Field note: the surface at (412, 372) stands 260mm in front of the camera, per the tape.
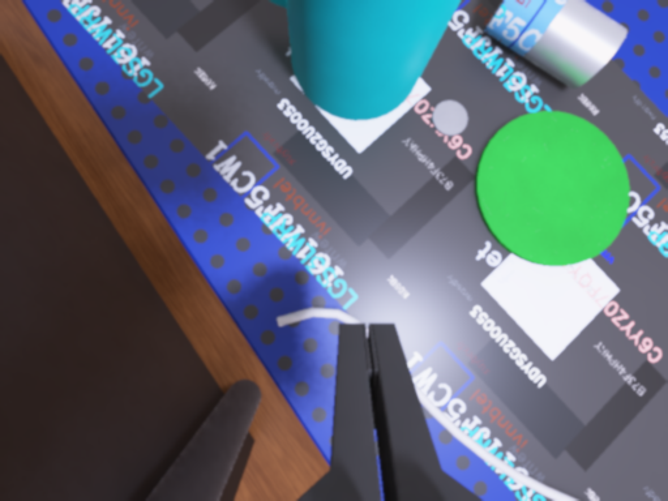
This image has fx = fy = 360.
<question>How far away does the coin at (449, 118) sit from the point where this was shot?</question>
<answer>274mm</answer>
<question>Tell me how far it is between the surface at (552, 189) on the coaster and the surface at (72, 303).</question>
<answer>976mm</answer>
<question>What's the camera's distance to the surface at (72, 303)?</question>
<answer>837mm</answer>
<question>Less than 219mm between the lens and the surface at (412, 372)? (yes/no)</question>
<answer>no</answer>
